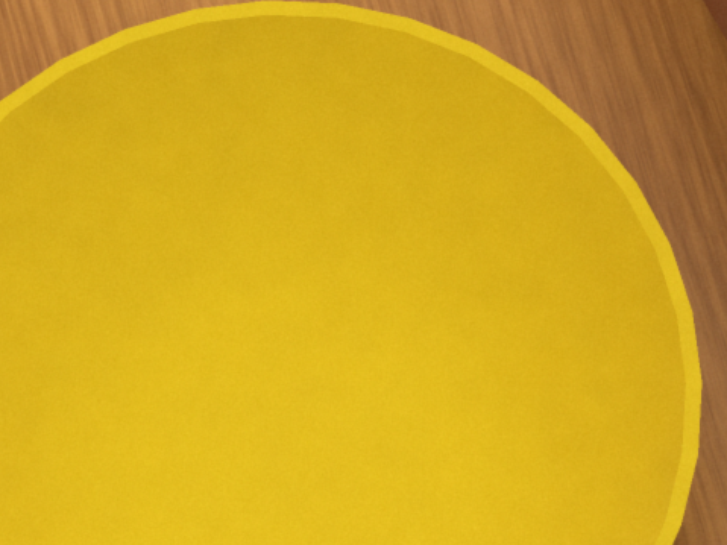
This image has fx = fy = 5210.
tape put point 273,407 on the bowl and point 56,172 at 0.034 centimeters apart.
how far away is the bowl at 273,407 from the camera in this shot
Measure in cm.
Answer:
Roughly 102.8 centimeters.
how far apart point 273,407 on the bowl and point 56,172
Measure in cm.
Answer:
I think there's been a mix-up: it looks like 6.3 centimeters, not 0.034 centimeters.
